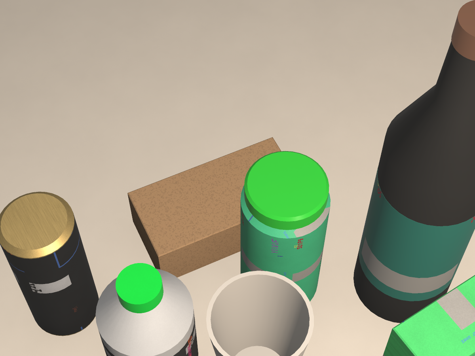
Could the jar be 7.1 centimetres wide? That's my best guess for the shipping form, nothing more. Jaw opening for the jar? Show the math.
Distance ~ 60.4 cm
Edges: (240, 216), (326, 230)
Size in pixels = sqrt((326 - 240)**2 + (230 - 216)**2) = 87 px
Focal length ~ 860 px
Real size = distance * size in pixels / focal length = 60.4 * 87 / 860 = 6.1 cm
